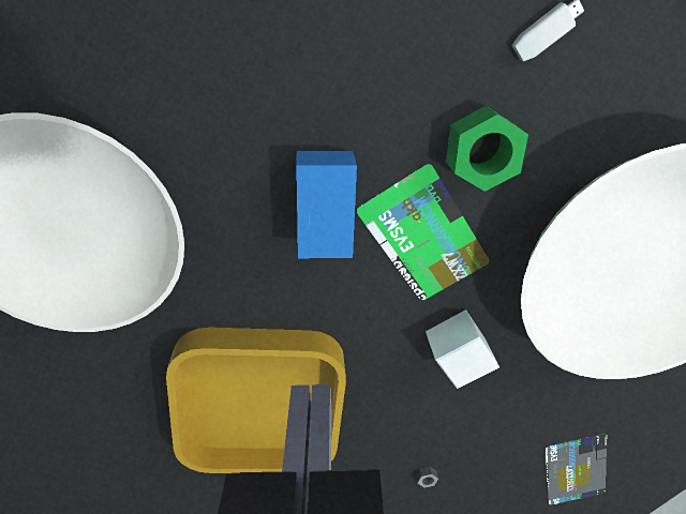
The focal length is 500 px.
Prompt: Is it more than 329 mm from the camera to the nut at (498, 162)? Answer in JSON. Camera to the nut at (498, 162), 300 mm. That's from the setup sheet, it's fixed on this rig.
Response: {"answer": false}

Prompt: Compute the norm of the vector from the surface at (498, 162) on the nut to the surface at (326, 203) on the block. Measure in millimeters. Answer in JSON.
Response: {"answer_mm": 106}

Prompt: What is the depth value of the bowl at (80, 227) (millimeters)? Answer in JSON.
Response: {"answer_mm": 309}

